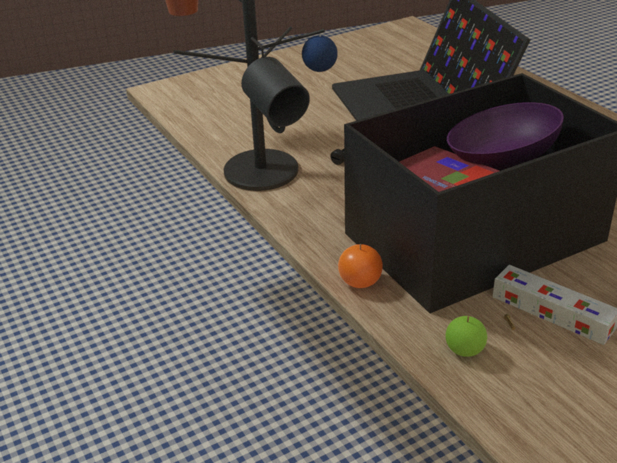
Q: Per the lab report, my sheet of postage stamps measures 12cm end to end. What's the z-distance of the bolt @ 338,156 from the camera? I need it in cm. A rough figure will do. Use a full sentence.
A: The range from the camera to the bolt @ 338,156 is 167cm.
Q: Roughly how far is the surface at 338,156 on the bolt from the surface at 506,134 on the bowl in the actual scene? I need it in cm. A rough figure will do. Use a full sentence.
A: A straight line from the surface at 338,156 on the bolt to the surface at 506,134 on the bowl would be 37cm long.
